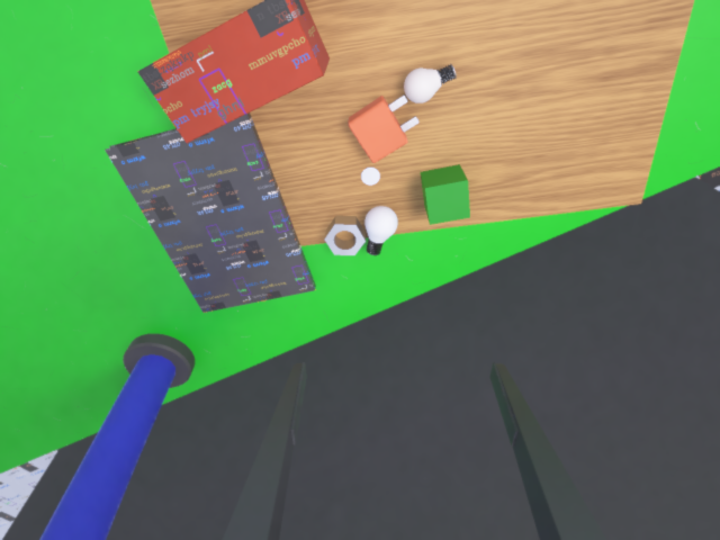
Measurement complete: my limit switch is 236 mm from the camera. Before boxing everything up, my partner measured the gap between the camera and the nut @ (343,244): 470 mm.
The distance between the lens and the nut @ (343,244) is 470 mm.
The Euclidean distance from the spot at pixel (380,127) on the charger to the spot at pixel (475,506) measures 533 mm.
